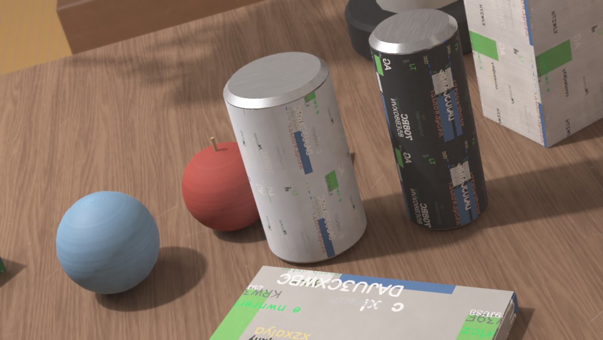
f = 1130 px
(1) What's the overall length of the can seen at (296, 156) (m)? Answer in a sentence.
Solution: The longest visible dimension of the can seen at (296, 156) is 0.134 metres.
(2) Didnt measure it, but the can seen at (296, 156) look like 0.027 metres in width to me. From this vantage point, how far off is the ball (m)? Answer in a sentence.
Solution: The distance between the lens and the ball is 0.701 metres.
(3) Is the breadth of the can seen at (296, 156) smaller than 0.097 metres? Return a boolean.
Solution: true
